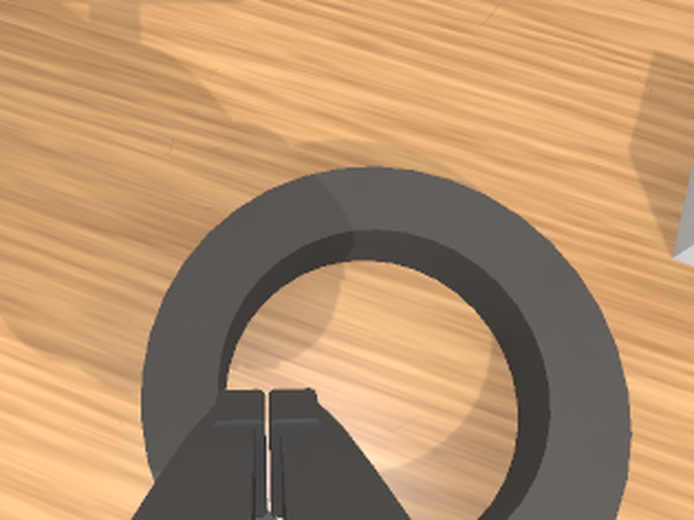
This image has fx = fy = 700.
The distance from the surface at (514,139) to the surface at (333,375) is 0.09 metres.
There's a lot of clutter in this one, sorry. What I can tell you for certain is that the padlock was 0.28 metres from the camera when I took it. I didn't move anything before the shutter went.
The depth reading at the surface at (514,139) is 0.22 metres.
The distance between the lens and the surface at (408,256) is 0.19 metres.
